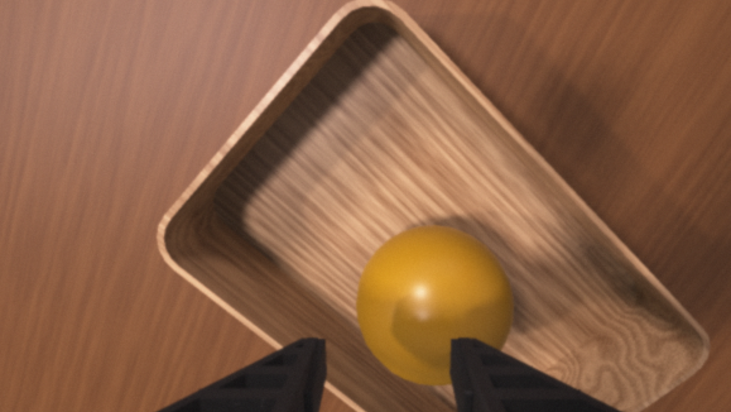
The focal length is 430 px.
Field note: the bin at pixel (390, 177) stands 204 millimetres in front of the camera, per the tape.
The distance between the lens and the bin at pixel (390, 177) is 204 millimetres.
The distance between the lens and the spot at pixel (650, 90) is 190 millimetres.
